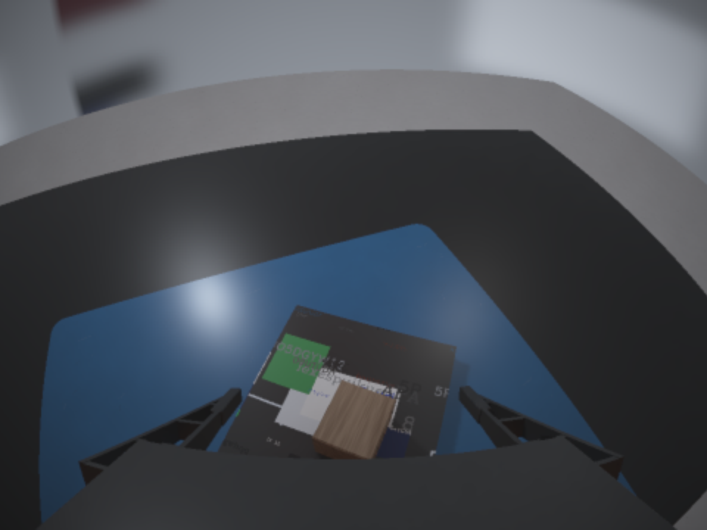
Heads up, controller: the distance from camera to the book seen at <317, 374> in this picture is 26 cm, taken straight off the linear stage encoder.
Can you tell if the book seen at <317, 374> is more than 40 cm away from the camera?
no

